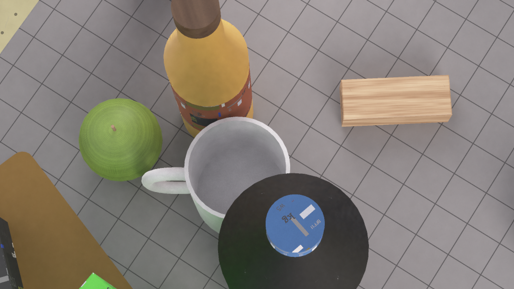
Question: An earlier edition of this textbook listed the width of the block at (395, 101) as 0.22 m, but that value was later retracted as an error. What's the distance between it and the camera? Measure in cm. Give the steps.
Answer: Actual span ≈ 3.8 cm
Edges: (394, 77), (396, 124)
Span in the image = √((396 − 394)² + (124 − 77)²) = 47 px
Focal length ≈ 1010 px
Depth = focal length × actual span ÷ span in the image = 1010 × 3.8 ÷ 47 = 81.7 cm
